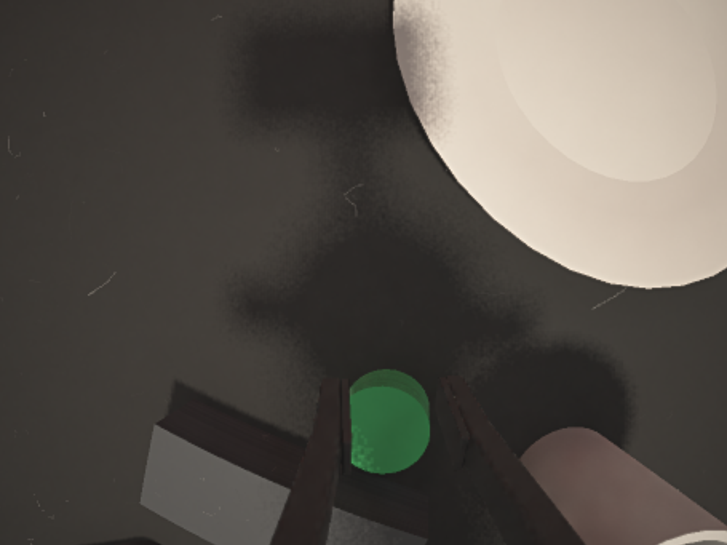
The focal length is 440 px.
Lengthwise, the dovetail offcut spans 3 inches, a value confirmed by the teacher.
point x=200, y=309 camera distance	7 inches
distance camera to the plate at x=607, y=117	6 inches
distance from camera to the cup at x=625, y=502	4 inches
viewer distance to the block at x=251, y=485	6 inches
